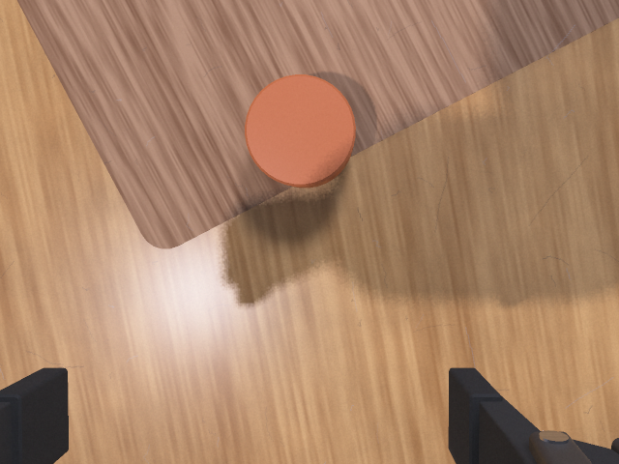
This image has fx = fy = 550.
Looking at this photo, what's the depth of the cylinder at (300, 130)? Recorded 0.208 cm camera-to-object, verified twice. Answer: 0.208 cm can't be right. It looks like about 0.208 meters.
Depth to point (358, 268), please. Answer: 0.24 meters
